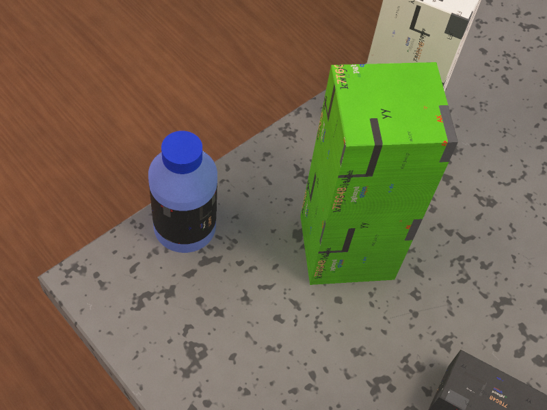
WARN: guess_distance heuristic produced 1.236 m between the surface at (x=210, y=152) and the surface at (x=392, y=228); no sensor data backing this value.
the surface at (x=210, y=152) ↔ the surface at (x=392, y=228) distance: 0.975 m
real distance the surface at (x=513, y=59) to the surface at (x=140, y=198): 0.831 m
